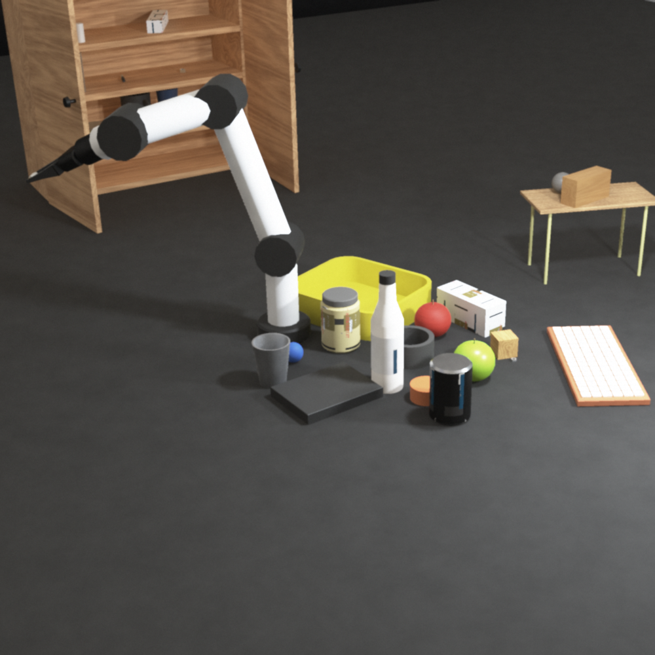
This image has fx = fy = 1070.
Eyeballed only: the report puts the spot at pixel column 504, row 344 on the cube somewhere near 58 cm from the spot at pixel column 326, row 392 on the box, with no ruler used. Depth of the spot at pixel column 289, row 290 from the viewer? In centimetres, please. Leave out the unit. 215
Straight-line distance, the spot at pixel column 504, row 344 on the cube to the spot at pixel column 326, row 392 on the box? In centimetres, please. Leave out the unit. 38
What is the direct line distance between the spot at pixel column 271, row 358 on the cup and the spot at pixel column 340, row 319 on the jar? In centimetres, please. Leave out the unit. 19
